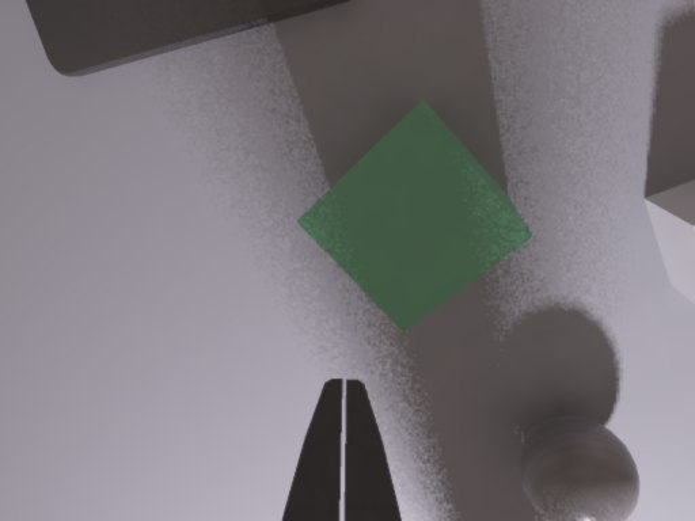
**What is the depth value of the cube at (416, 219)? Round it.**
17 centimeters

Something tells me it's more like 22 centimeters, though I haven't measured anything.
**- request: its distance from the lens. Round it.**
17 centimeters

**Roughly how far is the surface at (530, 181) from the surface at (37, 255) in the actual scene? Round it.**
27 centimeters

